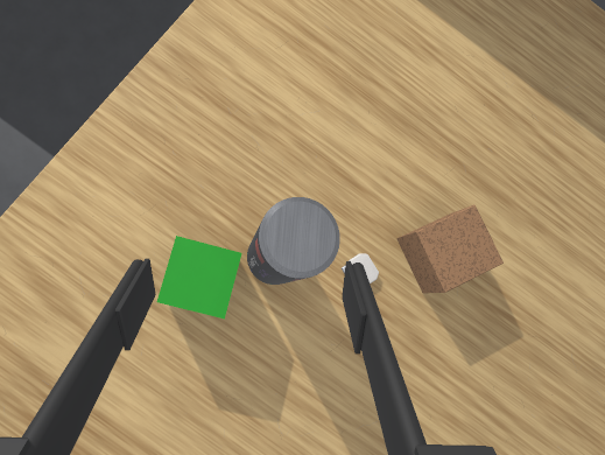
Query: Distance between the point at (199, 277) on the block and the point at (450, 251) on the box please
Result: roughly 0.227 m
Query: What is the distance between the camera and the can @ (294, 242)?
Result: roughly 0.244 m
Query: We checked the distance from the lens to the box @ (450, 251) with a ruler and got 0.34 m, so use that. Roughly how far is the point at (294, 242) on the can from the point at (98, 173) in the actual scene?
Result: roughly 0.21 m
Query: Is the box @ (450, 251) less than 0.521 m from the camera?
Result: yes
